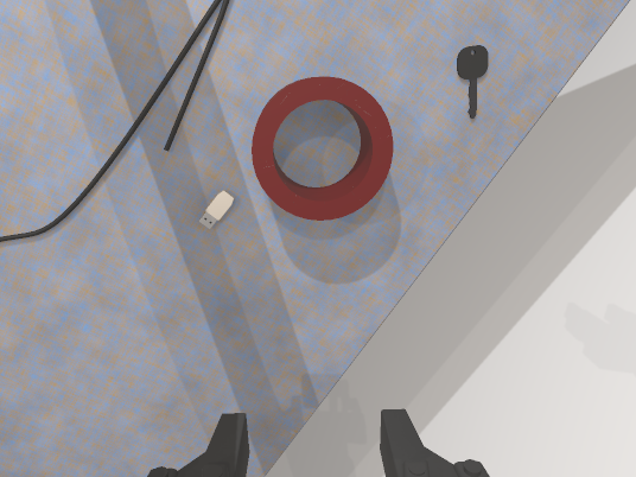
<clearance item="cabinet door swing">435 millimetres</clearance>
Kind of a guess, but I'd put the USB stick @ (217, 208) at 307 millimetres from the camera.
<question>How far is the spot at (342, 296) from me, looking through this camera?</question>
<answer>426 millimetres</answer>
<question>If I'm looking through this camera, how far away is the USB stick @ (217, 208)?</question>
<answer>376 millimetres</answer>
